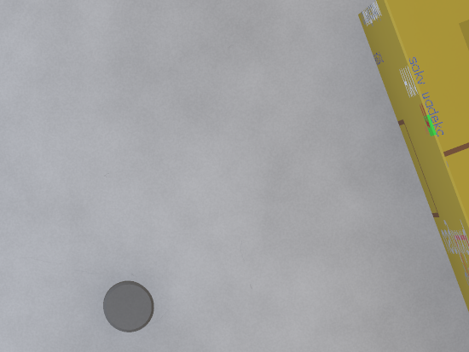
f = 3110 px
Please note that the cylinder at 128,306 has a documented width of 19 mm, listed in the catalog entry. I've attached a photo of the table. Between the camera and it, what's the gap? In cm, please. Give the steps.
Physical span = 1.9 cm (your figure)
Edge pixels: (110, 324), (146, 288)
Apparent span = sqrt((146 - 110)^2 + (324 - 288)^2) = 51 px
Depth = focal length * physical span / apparent span = 3110 * 1.9 / 51 = 115.9 cm
